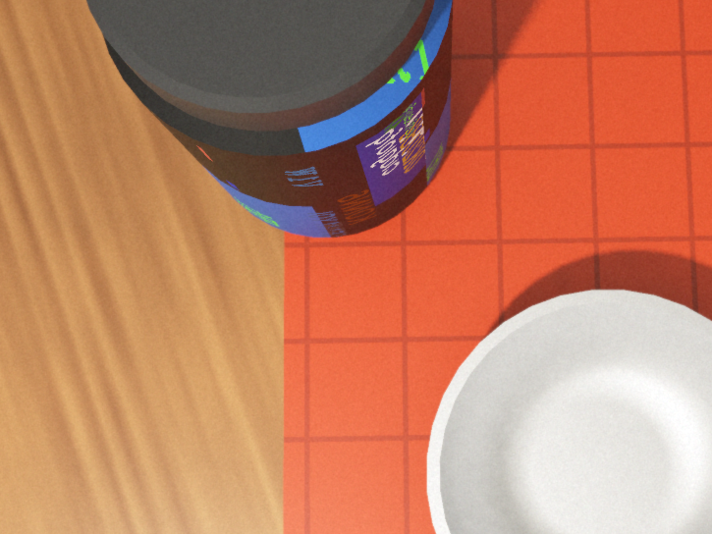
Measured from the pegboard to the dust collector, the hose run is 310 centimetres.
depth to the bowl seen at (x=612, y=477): 26.6 centimetres
